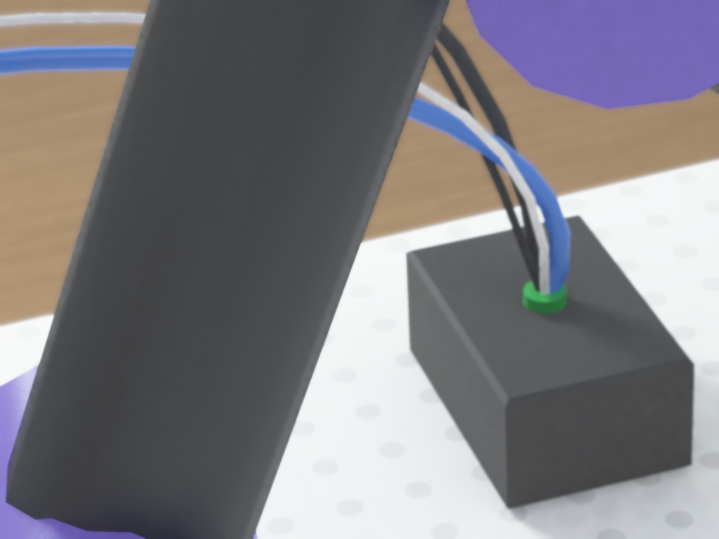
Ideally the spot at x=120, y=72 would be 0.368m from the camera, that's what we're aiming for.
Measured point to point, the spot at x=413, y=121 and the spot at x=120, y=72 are 0.299m apart.
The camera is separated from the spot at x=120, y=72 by 2.57m.
